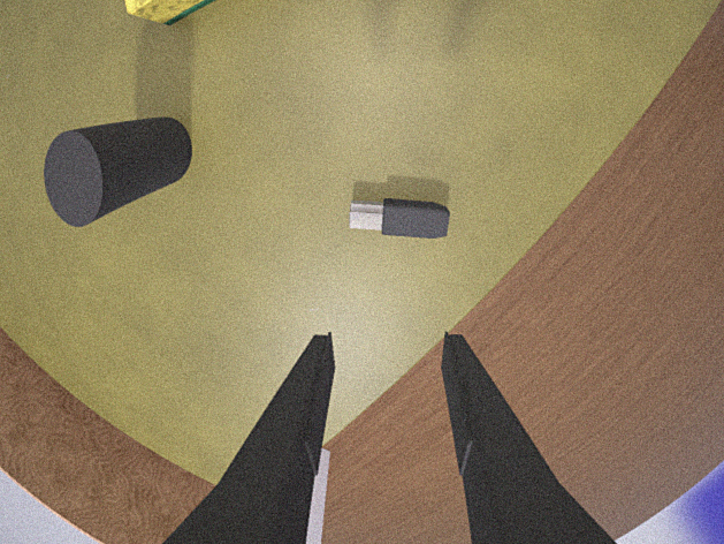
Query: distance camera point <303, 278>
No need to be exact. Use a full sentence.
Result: Measured from the camera, point <303, 278> is 0.18m away.
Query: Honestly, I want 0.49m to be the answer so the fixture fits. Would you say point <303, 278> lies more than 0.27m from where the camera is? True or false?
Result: false
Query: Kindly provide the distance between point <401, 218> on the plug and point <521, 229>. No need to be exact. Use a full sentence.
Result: Taking depth into account, point <401, 218> on the plug and point <521, 229> are 0.07m apart.
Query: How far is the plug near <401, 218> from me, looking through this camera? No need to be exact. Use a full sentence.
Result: Measured from the camera, the plug near <401, 218> is 0.15m away.
